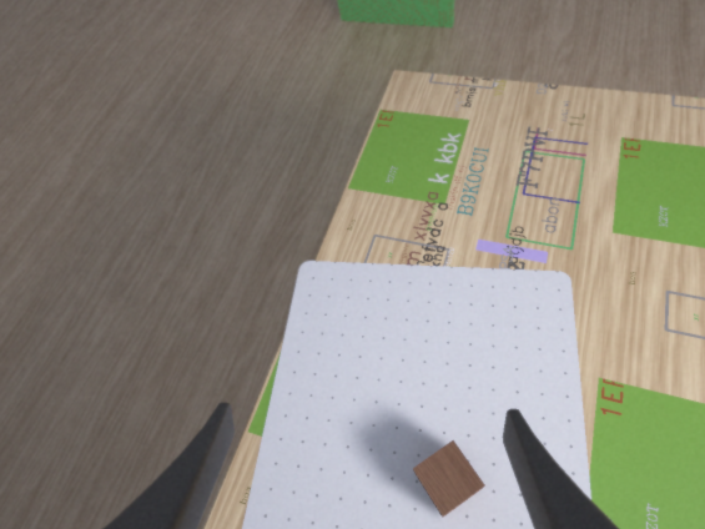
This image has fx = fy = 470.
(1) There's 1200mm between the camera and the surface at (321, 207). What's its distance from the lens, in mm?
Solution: 1200mm
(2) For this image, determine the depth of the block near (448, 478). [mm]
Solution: 263mm
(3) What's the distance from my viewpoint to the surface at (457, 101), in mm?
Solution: 451mm
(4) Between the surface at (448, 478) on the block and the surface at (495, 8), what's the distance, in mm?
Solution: 1597mm
